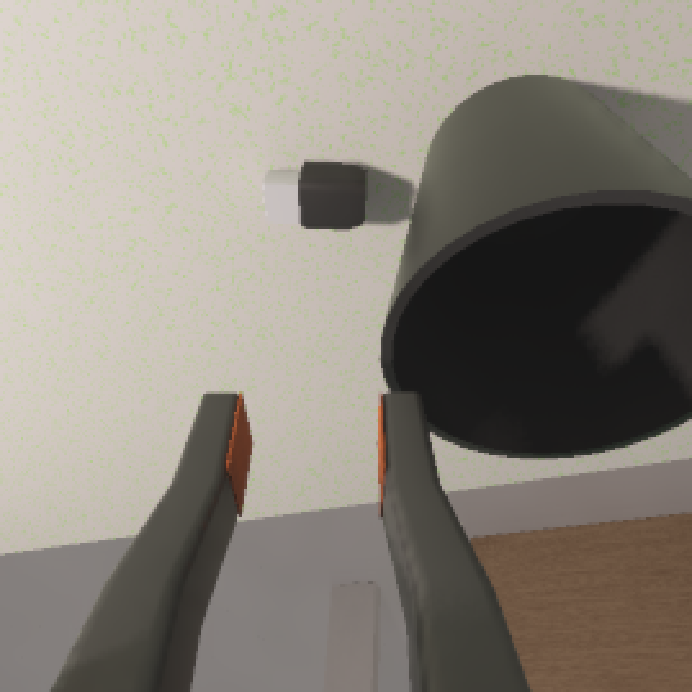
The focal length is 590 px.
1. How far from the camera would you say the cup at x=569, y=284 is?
Around 20.6 centimeters.
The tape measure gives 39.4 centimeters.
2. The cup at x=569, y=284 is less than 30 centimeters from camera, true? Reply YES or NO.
NO.
